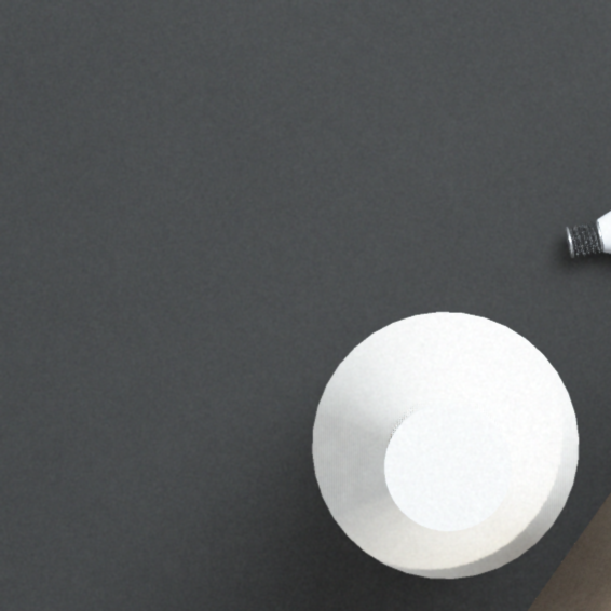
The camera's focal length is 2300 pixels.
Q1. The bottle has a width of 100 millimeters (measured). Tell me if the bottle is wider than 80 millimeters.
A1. Yes.

